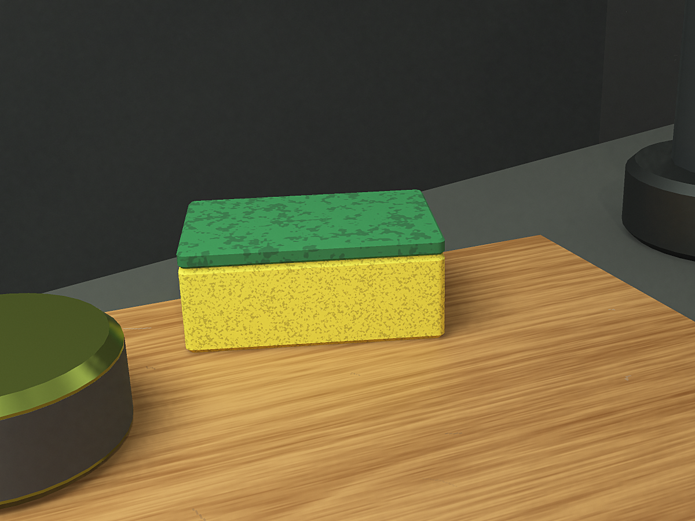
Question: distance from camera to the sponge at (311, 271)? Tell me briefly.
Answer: Roughly 36.1 cm from the viewpoint.

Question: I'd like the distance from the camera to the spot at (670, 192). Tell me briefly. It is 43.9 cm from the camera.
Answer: The depth is 43.9 cm.

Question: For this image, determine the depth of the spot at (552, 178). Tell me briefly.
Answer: 56.9 cm from the camera.

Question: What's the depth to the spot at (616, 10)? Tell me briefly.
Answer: It's 269.6 cm away.

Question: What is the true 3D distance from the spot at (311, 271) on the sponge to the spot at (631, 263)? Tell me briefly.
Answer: It comes to 16.3 cm.

